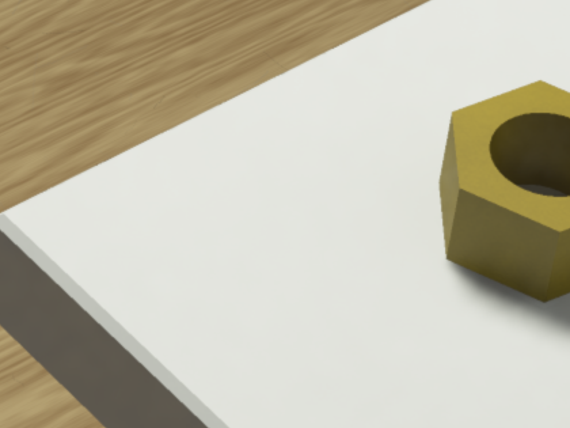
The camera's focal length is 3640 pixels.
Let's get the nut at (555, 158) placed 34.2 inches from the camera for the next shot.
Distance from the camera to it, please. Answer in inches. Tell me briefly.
About 29.4 inches from the camera.
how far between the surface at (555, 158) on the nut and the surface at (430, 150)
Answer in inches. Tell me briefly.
Roughly 1.1 inches.
